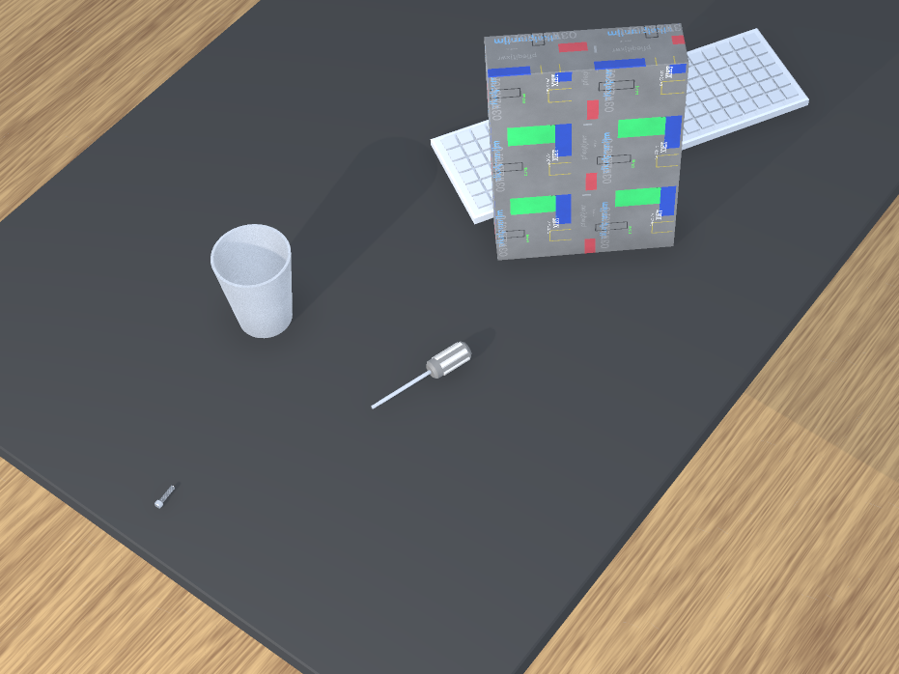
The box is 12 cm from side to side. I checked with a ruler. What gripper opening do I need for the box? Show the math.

Actual span = 12.0 cm, as given
There's nothing to calculate: the width is 12.0 cm.
